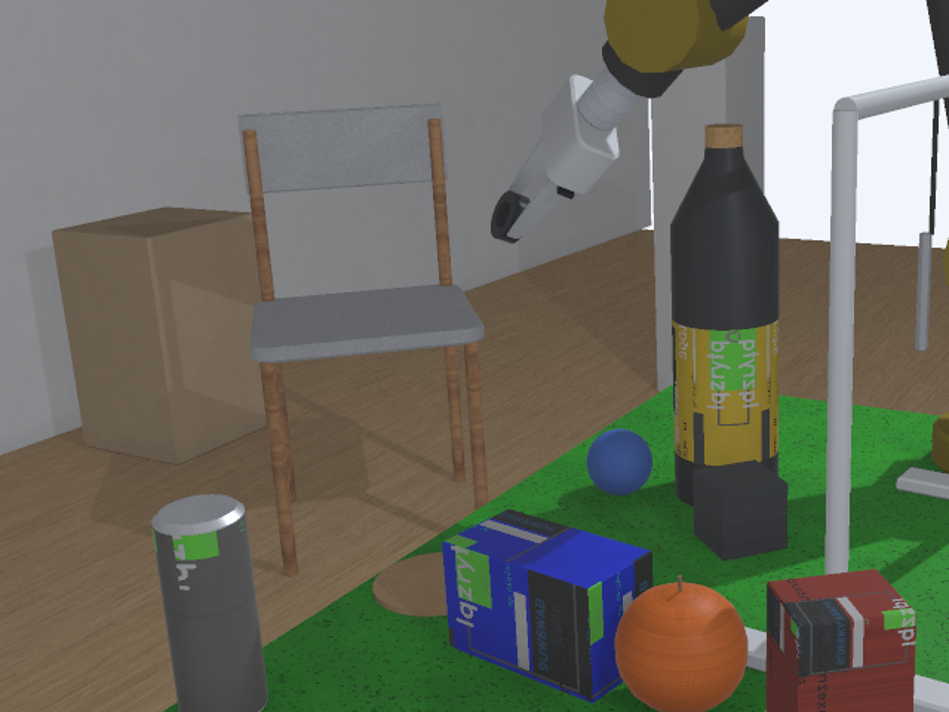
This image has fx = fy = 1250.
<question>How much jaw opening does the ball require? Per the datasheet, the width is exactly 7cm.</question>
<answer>7cm</answer>
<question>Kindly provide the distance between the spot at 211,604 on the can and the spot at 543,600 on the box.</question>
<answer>around 25.5cm</answer>
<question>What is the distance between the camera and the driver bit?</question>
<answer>around 107.2cm</answer>
